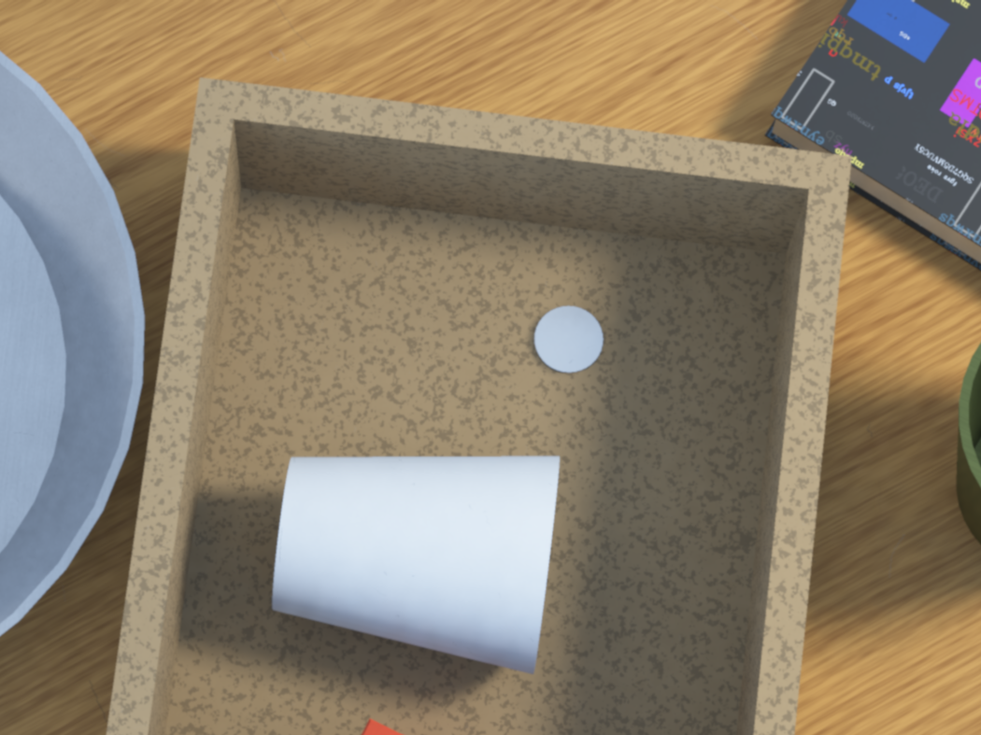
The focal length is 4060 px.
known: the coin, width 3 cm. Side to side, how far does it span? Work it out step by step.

True size ≈ 3.0 cm (given)
So the width is 3.0 cm.
